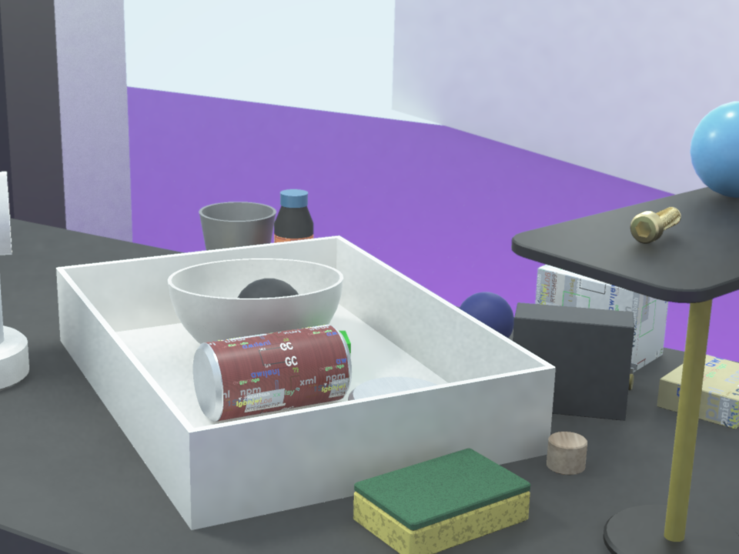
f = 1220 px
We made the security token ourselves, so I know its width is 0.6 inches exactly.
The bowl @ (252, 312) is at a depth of 42.1 inches.
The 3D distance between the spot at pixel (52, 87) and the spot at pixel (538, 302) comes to 63.1 inches.
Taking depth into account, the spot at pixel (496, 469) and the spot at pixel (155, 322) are 18.4 inches apart.
